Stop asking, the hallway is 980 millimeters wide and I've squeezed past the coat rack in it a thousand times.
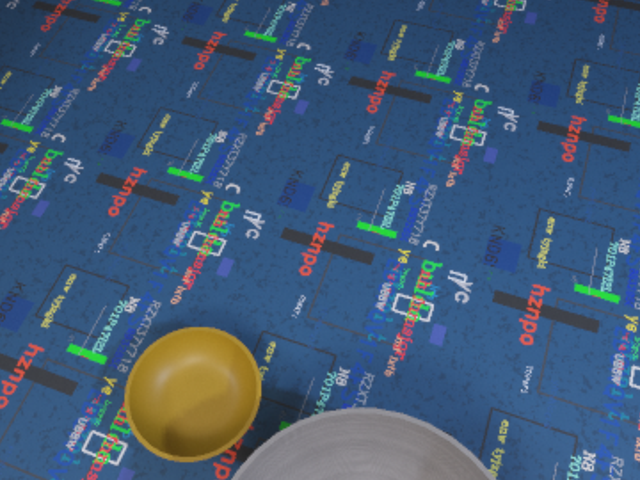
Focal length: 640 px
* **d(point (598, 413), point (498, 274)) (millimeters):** 116
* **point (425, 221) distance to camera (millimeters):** 507
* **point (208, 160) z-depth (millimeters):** 542
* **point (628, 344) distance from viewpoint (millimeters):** 453
